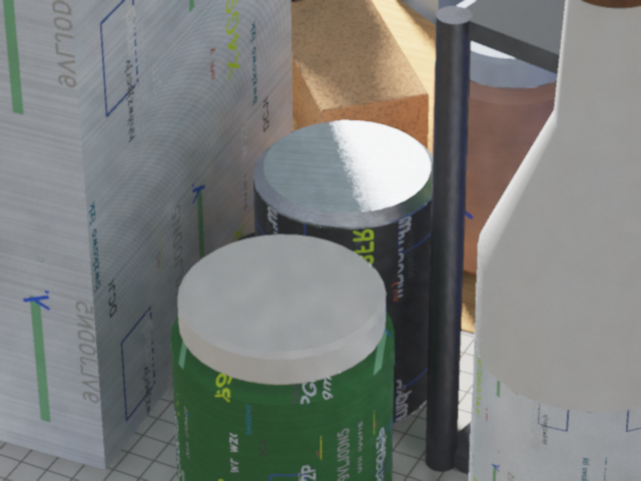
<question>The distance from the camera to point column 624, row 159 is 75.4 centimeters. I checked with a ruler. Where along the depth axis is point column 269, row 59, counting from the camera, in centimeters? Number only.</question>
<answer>105.8</answer>
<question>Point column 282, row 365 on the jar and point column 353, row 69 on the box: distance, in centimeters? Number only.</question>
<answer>33.2</answer>
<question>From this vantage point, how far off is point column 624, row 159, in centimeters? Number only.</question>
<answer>75.4</answer>
